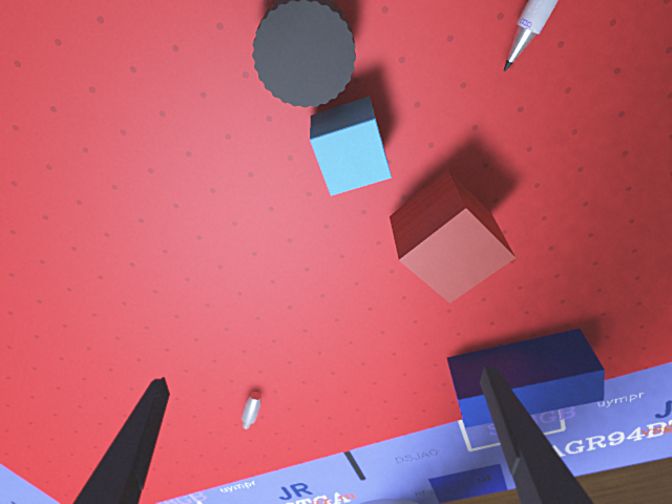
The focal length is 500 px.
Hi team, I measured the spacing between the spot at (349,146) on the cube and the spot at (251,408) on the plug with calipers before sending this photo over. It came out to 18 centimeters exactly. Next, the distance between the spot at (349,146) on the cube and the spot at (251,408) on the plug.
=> 18 centimeters
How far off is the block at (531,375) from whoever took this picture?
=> Roughly 26 centimeters
